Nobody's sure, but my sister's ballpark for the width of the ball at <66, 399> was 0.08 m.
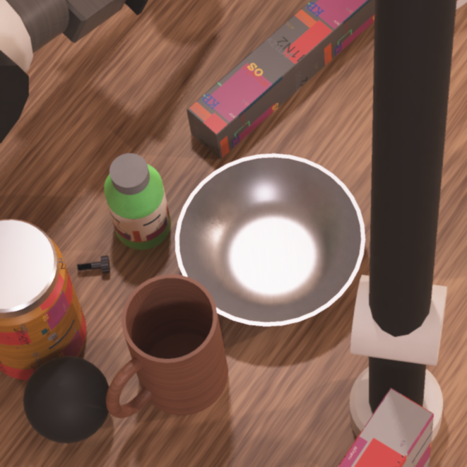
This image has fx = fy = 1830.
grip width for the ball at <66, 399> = 0.06 m.
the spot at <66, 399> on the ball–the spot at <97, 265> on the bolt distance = 0.15 m.
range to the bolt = 1.48 m.
